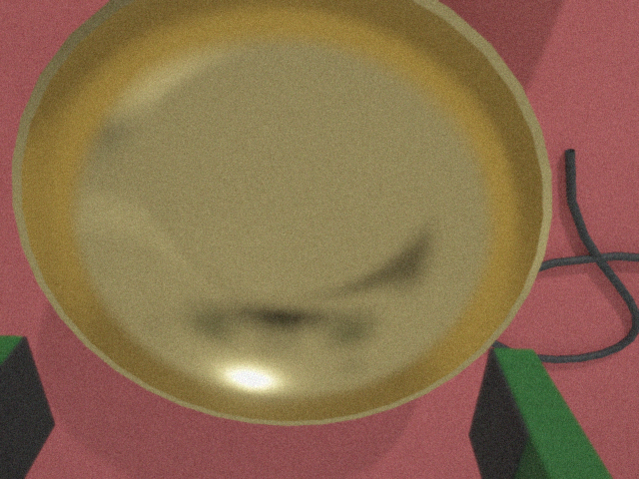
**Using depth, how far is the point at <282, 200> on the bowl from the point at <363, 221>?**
approximately 3.7 centimetres

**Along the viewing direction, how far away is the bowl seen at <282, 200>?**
approximately 21.9 centimetres

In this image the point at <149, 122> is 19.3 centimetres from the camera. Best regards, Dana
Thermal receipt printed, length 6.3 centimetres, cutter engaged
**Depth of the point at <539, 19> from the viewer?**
approximately 18.5 centimetres

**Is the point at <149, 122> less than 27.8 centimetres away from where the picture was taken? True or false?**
true

